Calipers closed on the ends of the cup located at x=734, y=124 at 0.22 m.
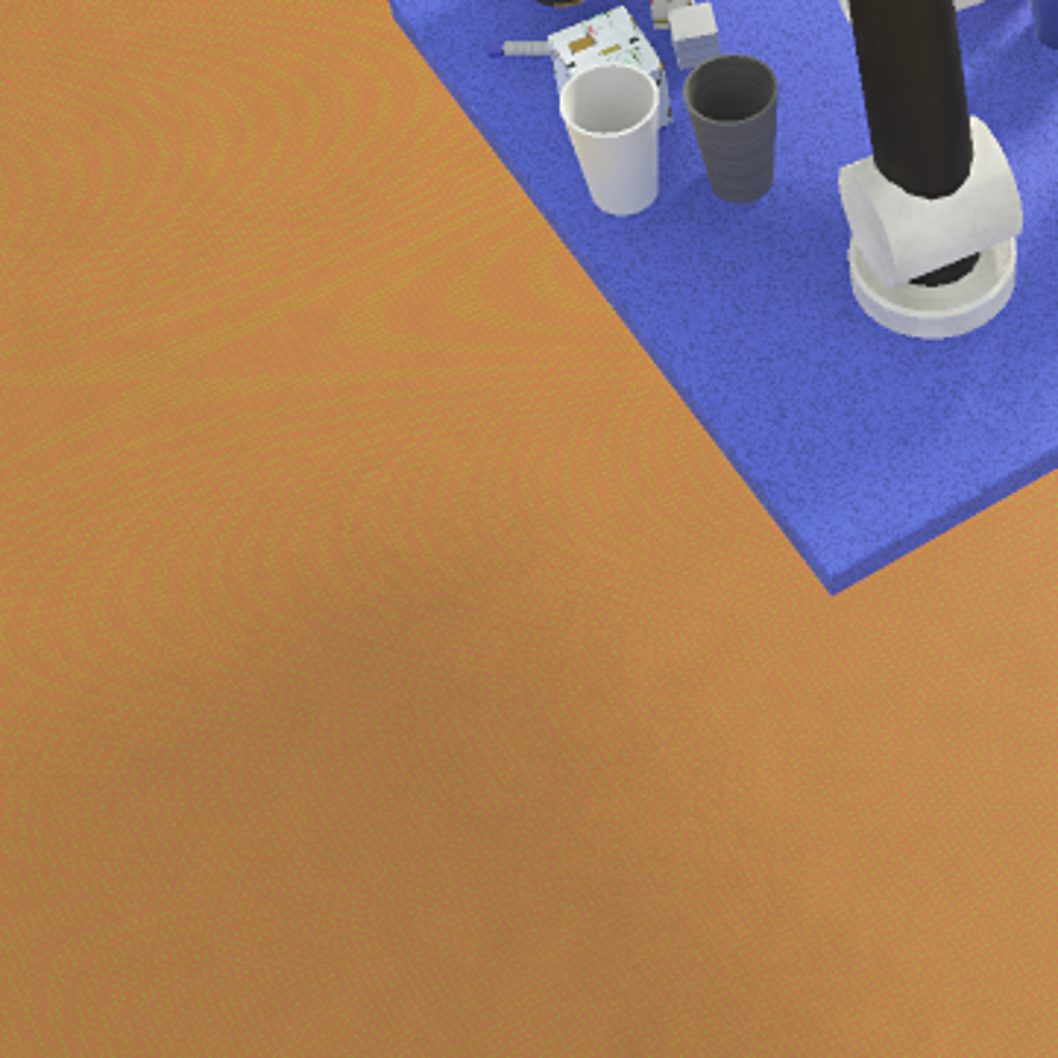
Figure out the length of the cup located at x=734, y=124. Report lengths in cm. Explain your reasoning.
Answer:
Physical span = 22.0 cm (from the question)
There's nothing to calculate: the length is 22.0 cm.
